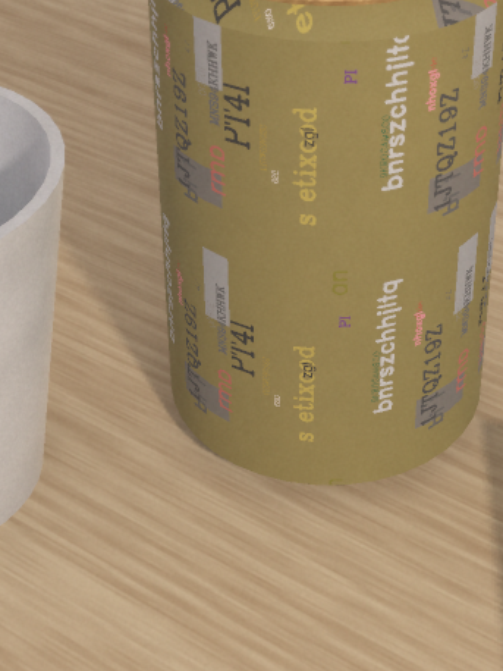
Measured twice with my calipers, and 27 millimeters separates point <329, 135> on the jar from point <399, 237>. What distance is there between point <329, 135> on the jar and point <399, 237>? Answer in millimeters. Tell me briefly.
27 millimeters
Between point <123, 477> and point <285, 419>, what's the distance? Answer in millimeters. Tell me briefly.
It comes to 42 millimeters.
